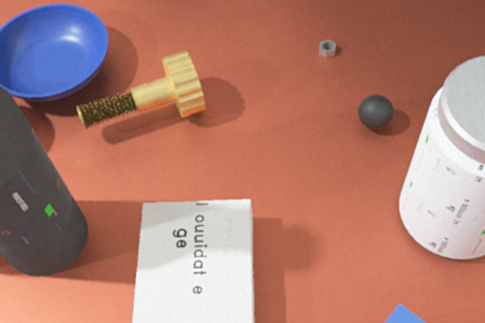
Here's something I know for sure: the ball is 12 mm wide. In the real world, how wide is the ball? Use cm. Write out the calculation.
Real size ≈ 1.2 cm (from the question)
So the width is 1.2 cm.
